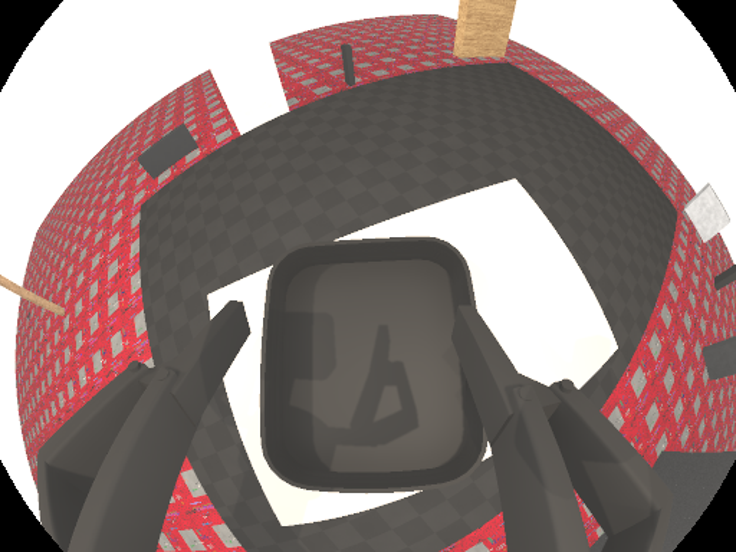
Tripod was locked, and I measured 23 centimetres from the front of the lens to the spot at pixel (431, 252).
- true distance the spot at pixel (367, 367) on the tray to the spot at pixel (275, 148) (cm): 33
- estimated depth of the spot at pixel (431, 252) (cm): 23
